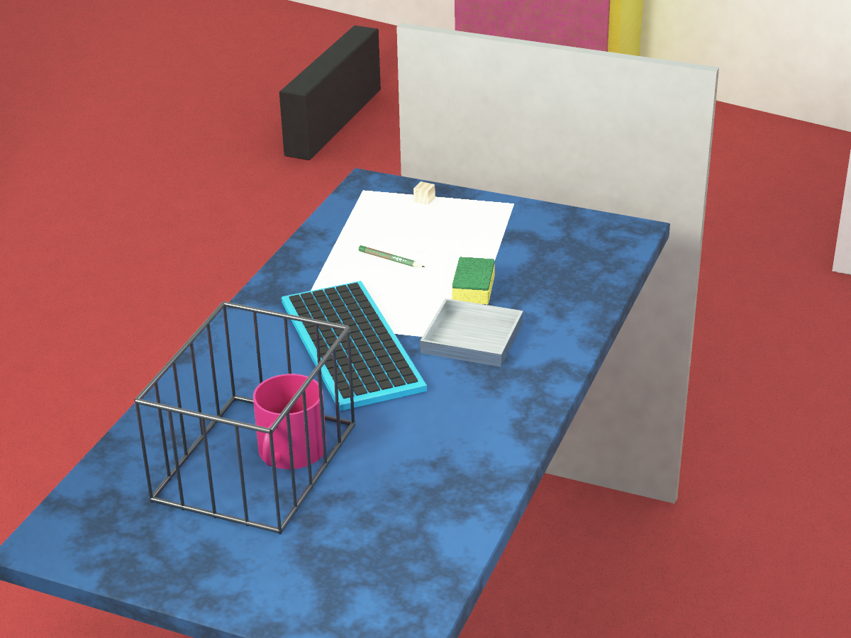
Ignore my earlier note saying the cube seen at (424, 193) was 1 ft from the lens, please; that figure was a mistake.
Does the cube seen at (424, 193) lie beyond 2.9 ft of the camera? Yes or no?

Yes

